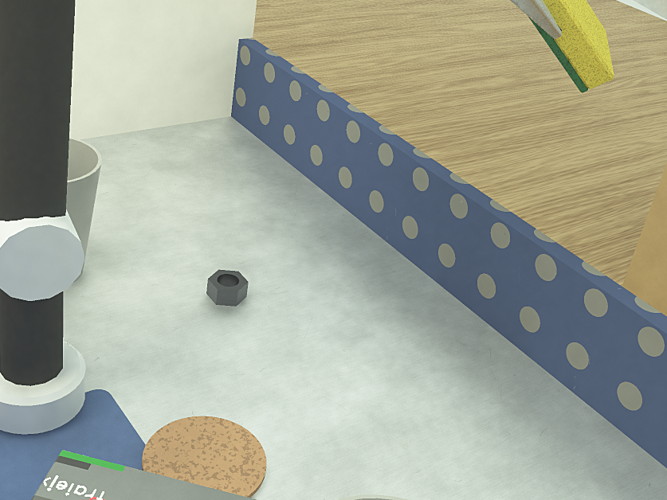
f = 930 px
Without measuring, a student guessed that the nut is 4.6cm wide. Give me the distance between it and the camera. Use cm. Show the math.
Physical span ≈ 3.6 cm
Edges: (207, 286), (247, 289)
Span in pixels = √((247 − 207)² + (289 − 286)²) = 40 px
Depth = focal length × physical span / span in pixels = 930 × 3.6 / 40 = 83.7 cm
